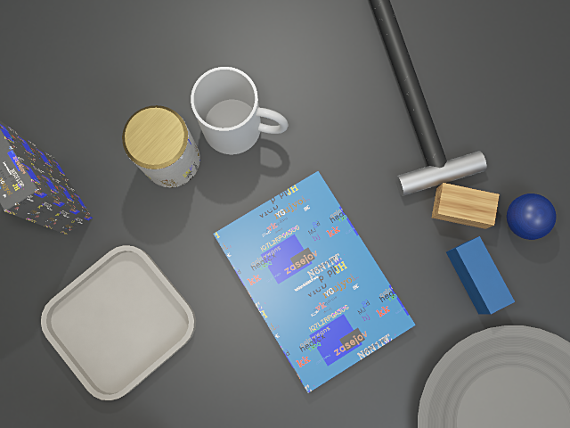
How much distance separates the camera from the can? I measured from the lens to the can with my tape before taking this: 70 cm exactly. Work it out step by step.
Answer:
Depth ≈ 70.0 cm (given)
No estimate is needed, so the answer is 70.0 cm.
